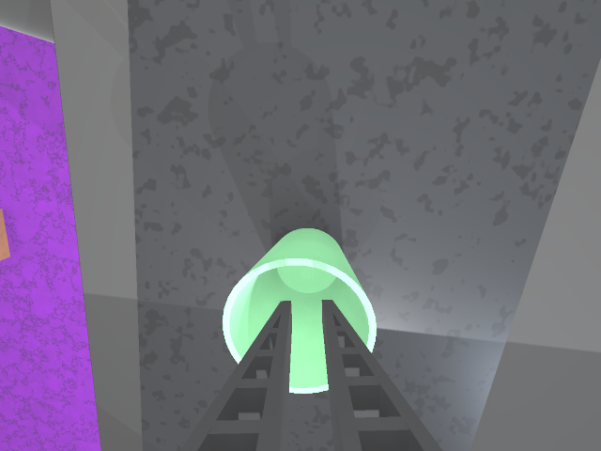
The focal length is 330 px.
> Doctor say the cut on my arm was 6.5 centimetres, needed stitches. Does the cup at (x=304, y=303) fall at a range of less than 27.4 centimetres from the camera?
Yes.
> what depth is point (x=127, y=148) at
20.4 centimetres.
